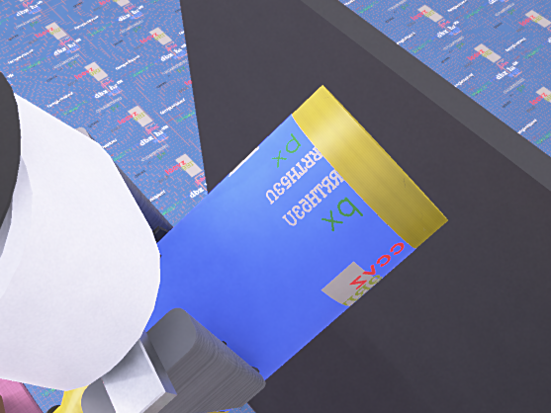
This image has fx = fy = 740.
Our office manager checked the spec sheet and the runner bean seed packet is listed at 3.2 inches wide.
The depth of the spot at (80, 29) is 82 inches.
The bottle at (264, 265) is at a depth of 10 inches.
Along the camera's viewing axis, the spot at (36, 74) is 78 inches out.
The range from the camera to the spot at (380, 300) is 27 inches.
